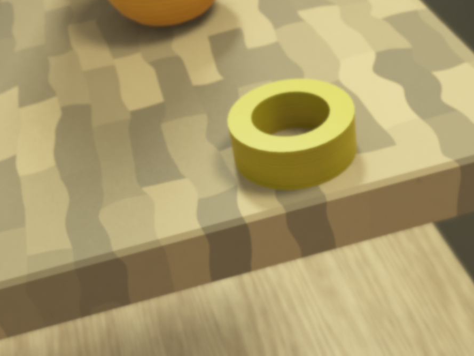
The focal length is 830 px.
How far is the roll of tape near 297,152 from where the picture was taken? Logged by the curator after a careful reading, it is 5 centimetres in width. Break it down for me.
Physical size = 5.0 cm, as given
Edge pixels: (231, 143), (355, 125)
Size in pixels = √((355 − 231)² + (143 − 125)²) = 125 px
Depth = focal length × physical size / size in pixels = 830 × 5.0 / 125 = 33.2 cm
